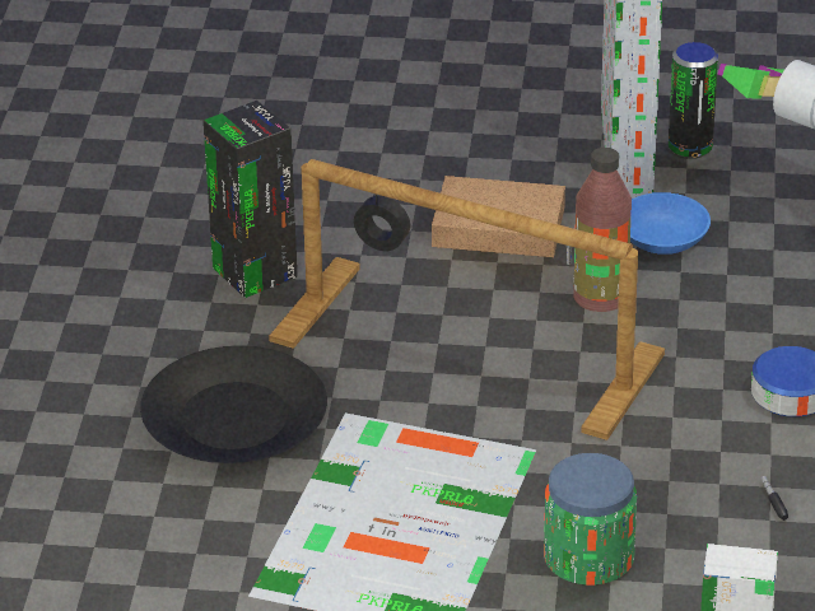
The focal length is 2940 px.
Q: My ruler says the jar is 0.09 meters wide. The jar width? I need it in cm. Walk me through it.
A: Real size ≈ 9.0 cm (given)
So the width is 9.0 cm.
